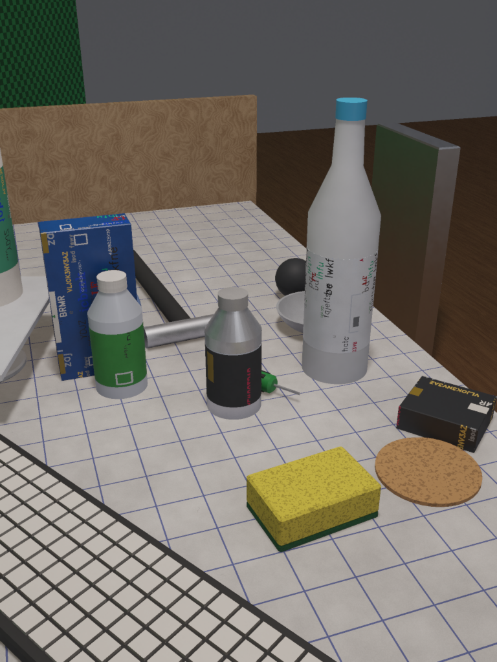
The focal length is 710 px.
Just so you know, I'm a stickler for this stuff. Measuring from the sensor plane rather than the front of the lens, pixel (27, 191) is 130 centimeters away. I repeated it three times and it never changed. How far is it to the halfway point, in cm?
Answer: 65 centimeters
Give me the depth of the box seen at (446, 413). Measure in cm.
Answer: 71.3 centimeters
